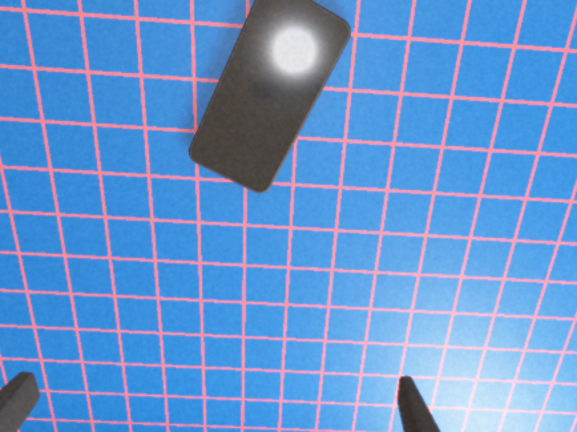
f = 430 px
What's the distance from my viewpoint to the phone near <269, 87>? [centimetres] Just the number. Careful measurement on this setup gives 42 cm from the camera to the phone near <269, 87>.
42

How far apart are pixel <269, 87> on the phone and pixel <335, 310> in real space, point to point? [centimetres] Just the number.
27.7

